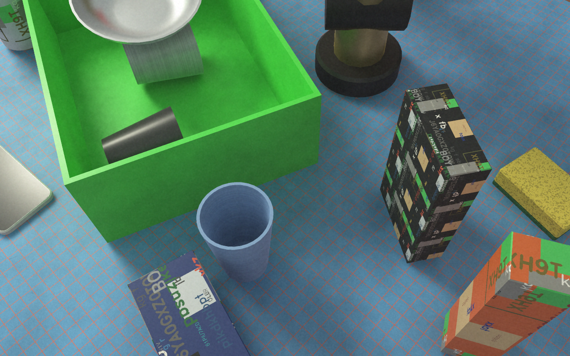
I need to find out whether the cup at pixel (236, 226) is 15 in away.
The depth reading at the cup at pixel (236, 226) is 20 in.
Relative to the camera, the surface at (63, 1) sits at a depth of 28 in.
